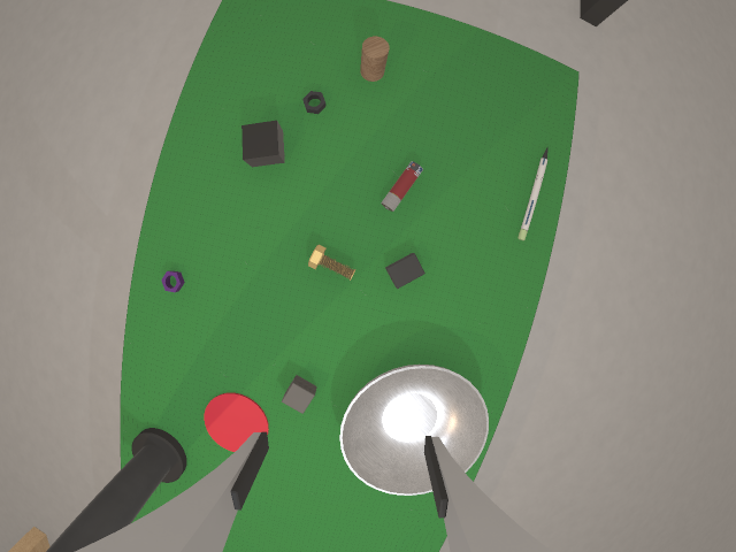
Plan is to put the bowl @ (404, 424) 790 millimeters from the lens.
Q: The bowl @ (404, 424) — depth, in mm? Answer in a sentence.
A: In camera coordinates, the bowl @ (404, 424) has a depth of 470 millimetres.
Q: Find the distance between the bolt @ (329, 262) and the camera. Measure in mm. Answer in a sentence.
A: Seen from the camera, the bolt @ (329, 262) lies at a depth of 434 millimetres.
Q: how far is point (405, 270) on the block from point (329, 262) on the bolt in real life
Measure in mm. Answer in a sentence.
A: The Euclidean distance from point (329, 262) on the bolt to point (405, 270) on the block measures 90 millimetres.
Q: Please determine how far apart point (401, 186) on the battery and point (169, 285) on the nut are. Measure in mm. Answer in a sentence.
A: The direct distance between point (401, 186) on the battery and point (169, 285) on the nut works out to 323 millimetres.
